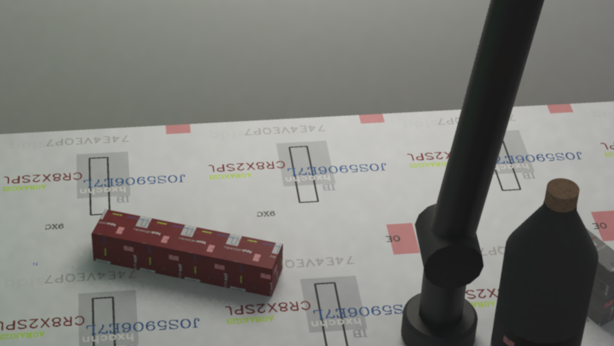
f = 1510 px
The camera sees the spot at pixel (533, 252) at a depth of 1.4 m.
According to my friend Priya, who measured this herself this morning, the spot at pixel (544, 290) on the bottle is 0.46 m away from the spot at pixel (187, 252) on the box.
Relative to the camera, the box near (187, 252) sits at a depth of 1.69 m.
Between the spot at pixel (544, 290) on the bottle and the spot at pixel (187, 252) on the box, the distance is 0.46 m.
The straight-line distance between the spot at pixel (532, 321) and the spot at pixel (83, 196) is 0.64 m.
